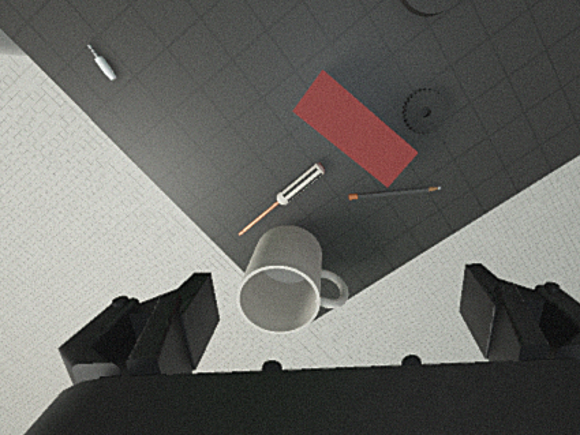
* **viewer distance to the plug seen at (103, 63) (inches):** 15.5
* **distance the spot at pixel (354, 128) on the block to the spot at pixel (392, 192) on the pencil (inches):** 4.2
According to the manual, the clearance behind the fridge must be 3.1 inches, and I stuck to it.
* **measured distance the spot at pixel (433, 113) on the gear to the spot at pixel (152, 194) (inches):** 40
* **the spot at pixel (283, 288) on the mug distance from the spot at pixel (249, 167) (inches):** 6.5
